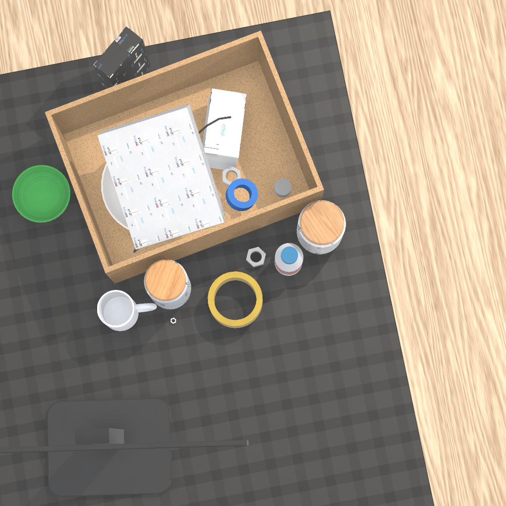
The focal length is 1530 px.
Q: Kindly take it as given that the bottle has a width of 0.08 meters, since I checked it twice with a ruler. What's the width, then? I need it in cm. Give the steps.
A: Physical size ≈ 8.0 cm (from the question)
There's nothing to calculate: the width is 8.0 cm.
